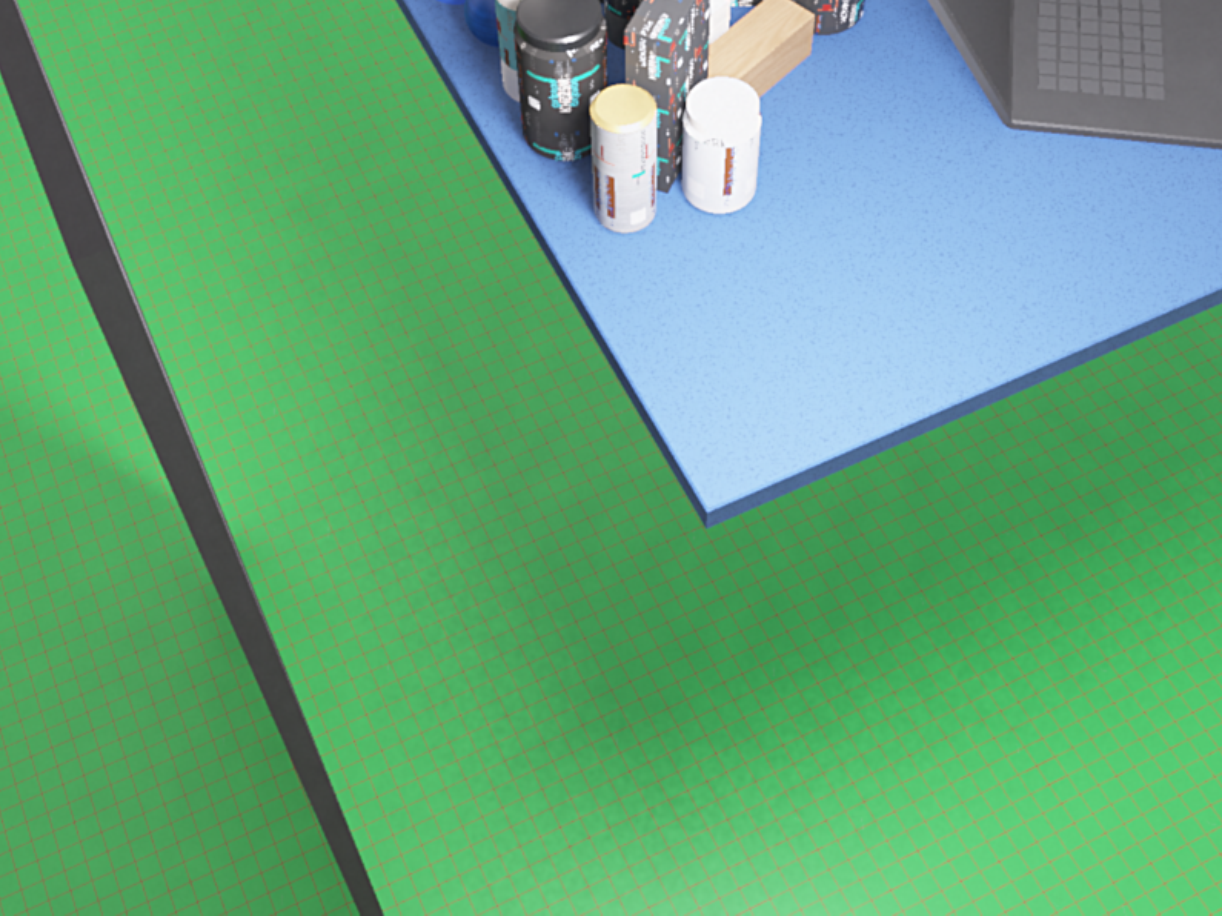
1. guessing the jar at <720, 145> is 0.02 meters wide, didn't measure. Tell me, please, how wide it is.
0.06 meters
